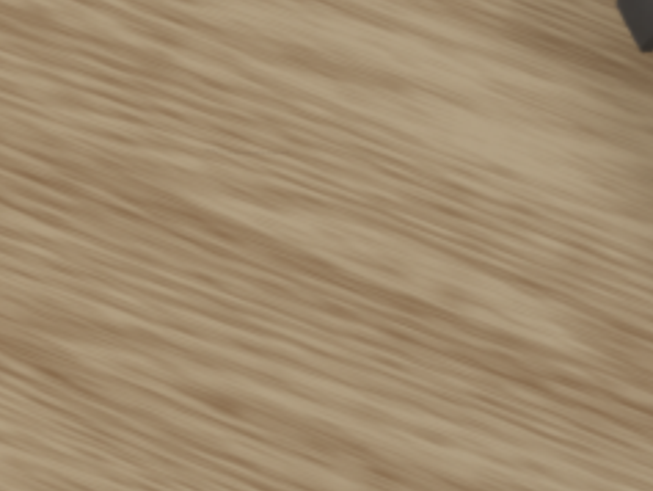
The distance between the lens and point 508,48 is 11.6 inches.
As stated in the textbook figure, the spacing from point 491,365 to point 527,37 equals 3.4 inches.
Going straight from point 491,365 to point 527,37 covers 3.4 inches.
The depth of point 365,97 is 11.8 inches.
